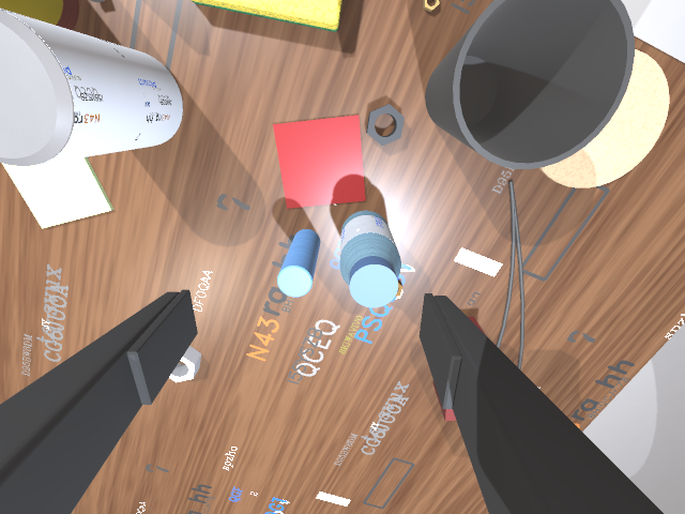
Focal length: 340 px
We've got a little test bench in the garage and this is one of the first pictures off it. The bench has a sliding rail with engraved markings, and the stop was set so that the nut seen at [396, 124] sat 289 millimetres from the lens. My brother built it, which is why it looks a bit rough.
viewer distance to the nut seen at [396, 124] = 289 millimetres
